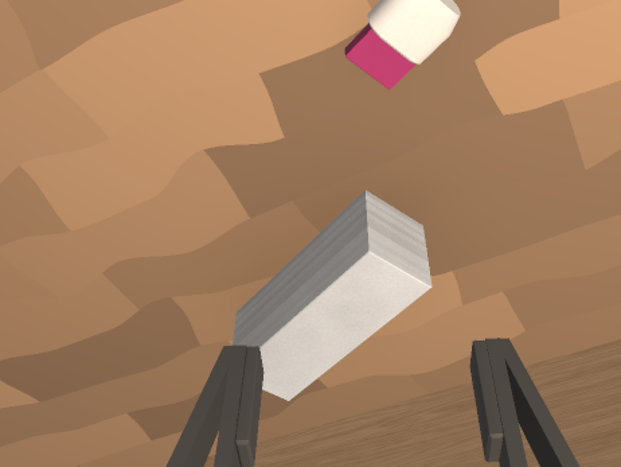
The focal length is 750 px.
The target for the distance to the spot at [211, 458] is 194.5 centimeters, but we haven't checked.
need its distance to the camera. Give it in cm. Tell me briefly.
160 centimeters or so.
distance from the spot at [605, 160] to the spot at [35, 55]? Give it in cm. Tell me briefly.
Straight line: 18.2 centimeters.
